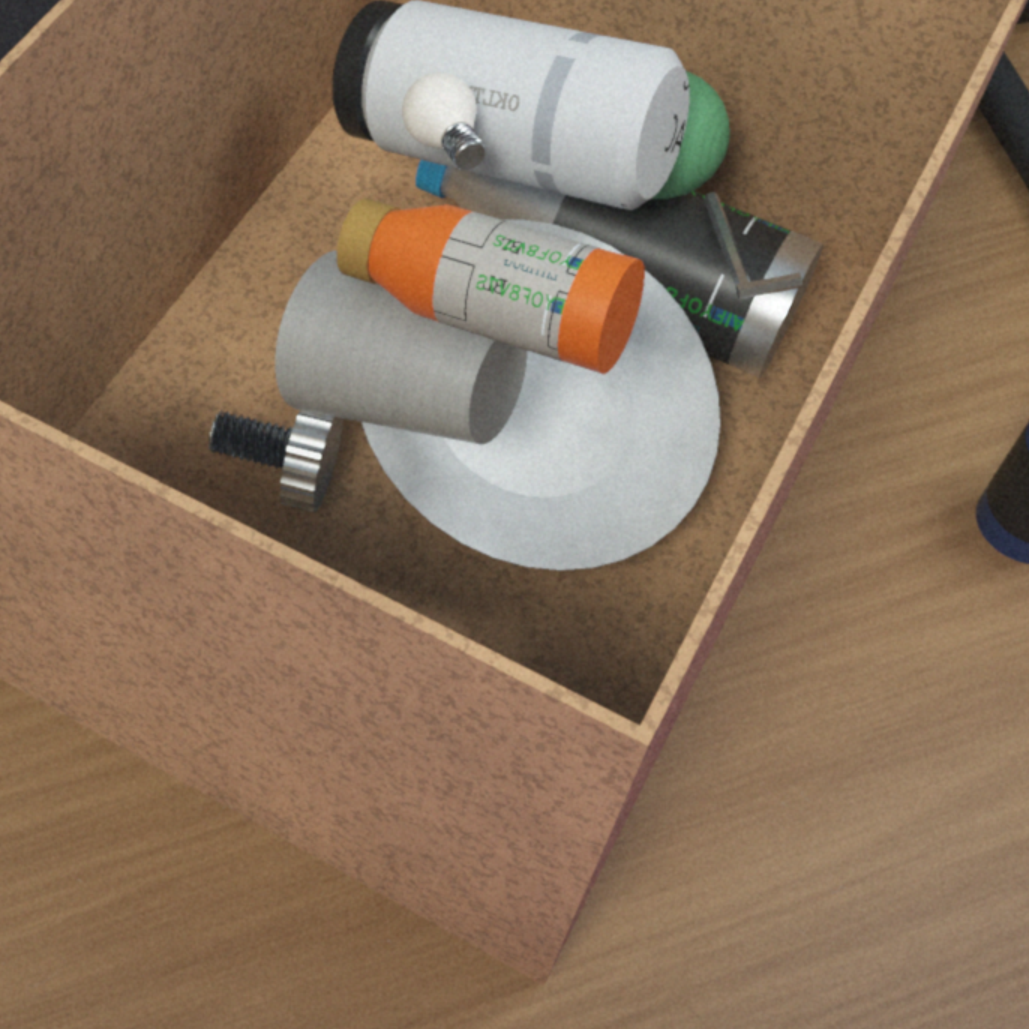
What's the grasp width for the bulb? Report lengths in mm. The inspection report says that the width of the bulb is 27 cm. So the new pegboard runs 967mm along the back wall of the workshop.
27 cm can't be right. It looks like about 27mm.

